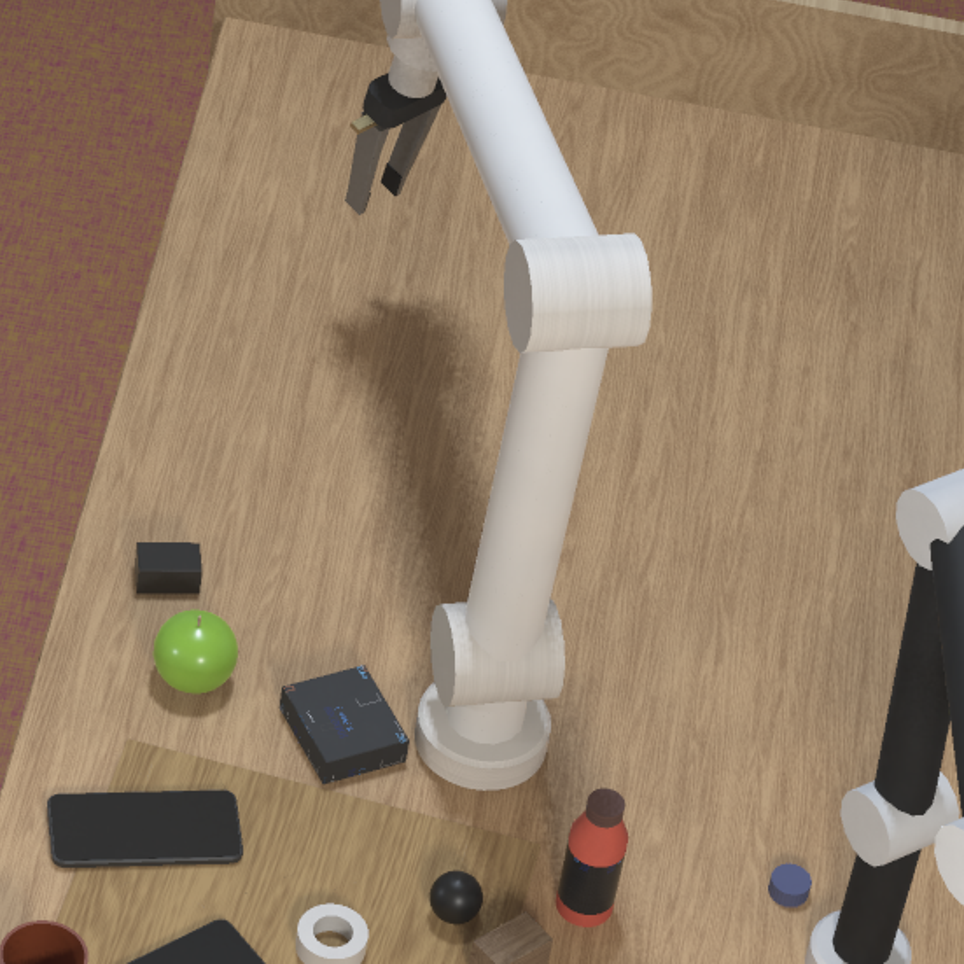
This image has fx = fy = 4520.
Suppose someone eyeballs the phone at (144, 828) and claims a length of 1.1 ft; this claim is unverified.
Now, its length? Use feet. 0.5
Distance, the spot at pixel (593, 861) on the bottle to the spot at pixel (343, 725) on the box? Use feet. 0.9
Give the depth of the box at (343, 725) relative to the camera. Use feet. 12.2
